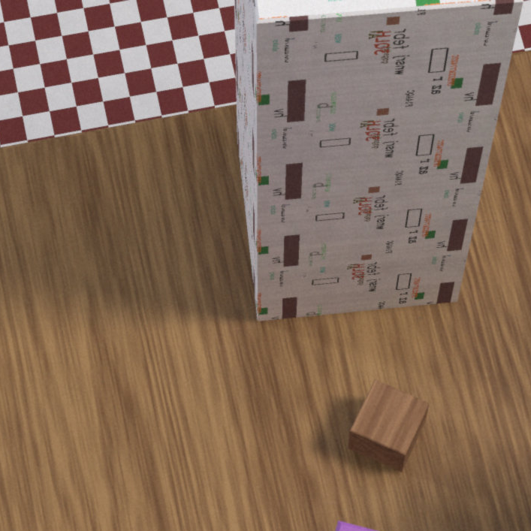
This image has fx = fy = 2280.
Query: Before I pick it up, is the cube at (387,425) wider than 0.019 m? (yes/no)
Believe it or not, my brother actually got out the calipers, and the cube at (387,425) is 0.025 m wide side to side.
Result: yes
